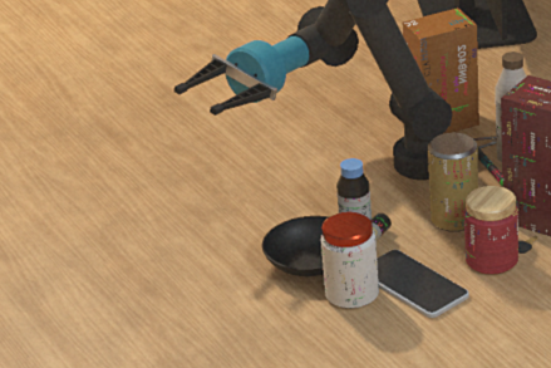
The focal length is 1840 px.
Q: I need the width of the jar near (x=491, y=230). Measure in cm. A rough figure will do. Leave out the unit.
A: 7
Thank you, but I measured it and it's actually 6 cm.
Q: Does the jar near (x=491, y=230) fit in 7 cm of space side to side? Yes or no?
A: yes
